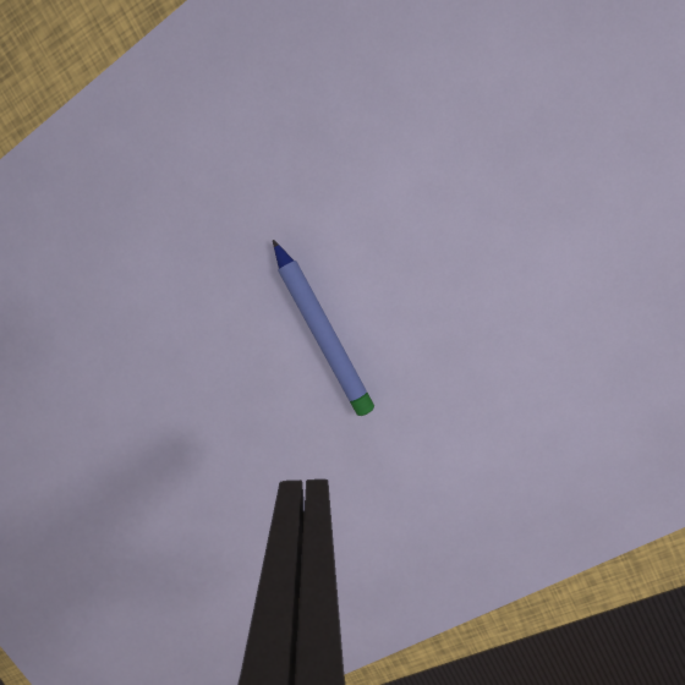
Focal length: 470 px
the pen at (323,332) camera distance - 201 mm.
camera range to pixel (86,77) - 201 mm.
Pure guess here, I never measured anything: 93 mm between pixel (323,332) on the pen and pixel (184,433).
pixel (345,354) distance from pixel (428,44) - 127 mm.
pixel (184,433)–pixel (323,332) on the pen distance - 89 mm.
